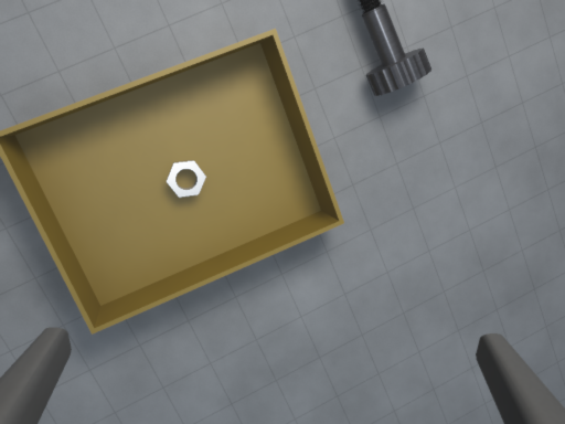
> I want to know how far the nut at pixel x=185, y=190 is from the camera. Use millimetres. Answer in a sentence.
That's 408 millimetres.
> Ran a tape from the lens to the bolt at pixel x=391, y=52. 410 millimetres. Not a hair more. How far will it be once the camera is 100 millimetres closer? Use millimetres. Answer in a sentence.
It works out to 310 millimetres.
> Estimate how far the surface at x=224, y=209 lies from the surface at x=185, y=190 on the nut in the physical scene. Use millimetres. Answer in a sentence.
I get 38 millimetres.
